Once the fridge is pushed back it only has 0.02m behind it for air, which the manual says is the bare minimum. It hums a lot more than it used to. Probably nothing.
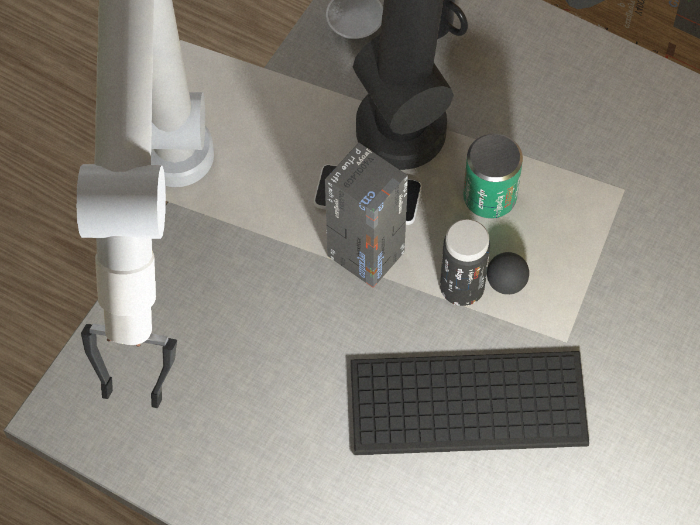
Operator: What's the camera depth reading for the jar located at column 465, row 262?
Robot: 2.38m, roughly.
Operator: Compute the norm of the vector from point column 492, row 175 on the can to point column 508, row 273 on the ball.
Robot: About 0.13m apart.
